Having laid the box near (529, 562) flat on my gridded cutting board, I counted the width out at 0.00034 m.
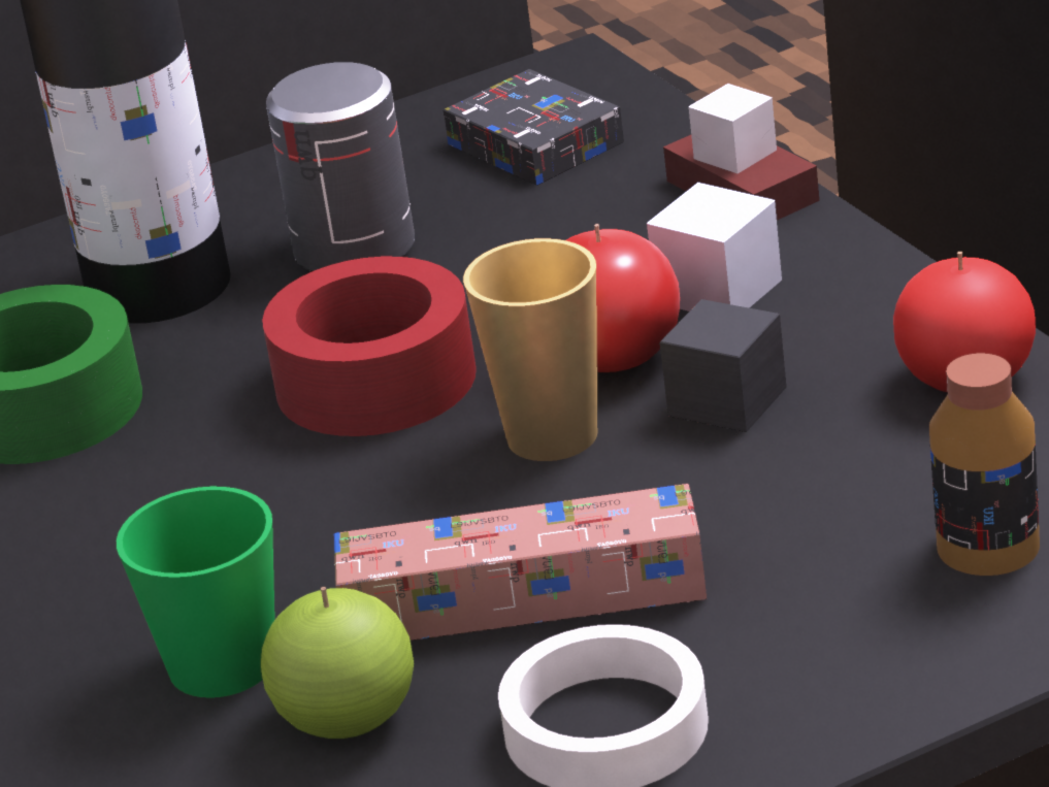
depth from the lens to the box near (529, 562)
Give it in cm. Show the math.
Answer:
0.00034 m can't be right, so I'll go by the picture.
Real span ≈ 5.7 cm
Edges: (510, 509), (526, 623)
Span in the image = √((526 - 510)² + (623 - 509)²) = 115 px
Focal length ≈ 3080 px
Depth = focal length · real span / span in the image = 3080 · 5.7 / 115 = 152.7 cm
